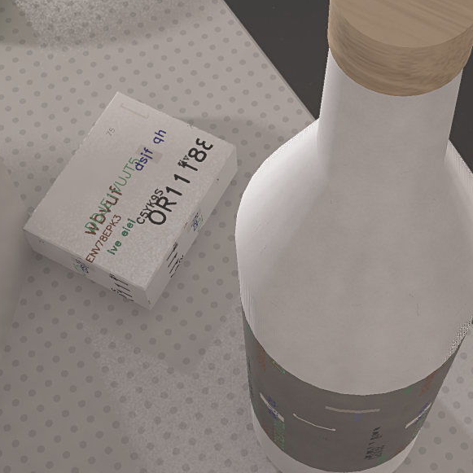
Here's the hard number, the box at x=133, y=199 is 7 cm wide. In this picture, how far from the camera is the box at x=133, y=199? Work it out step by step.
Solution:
Actual span = 7.0 cm (as stated)
Opposite edges: (71, 158), (196, 236)
Span in pixels = sqrt((196 - 71)**2 + (236 - 158)**2) = 147 px
Focal length ~ 1060 px
Depth = focal length * actual span / span in pixels = 1060 * 7.0 / 147 = 50.5 cm
